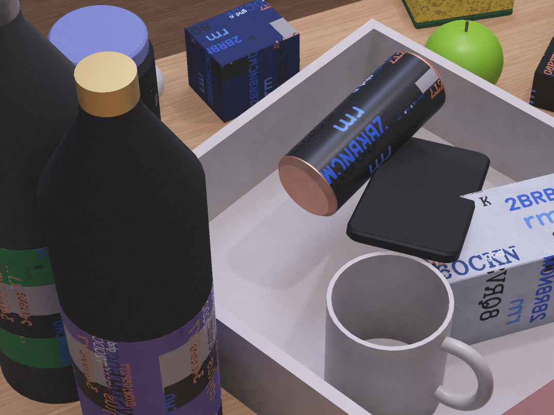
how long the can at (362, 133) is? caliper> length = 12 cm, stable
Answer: 12 cm
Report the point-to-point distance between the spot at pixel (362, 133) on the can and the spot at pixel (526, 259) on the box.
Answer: about 12.3 cm
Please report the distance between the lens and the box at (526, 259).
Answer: about 73.1 cm
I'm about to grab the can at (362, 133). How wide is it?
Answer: about 4.4 cm
